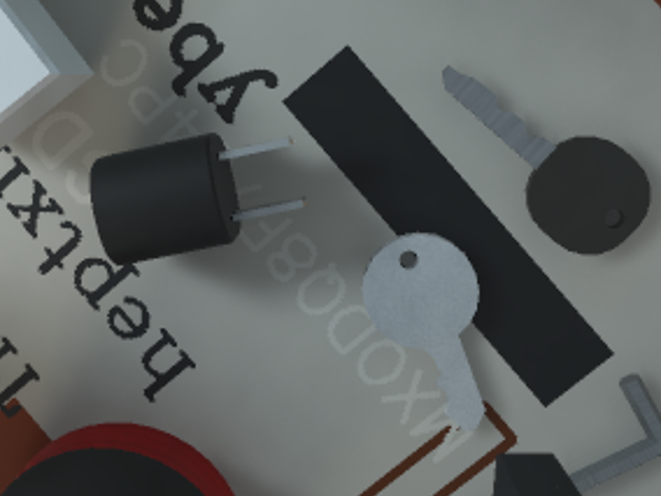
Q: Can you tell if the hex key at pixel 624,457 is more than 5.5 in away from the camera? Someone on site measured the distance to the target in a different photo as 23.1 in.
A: Yes.
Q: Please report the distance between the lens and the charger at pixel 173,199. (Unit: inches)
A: It's about 7.1 in away.
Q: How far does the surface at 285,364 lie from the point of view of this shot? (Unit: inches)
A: I'd say 8.5 in.
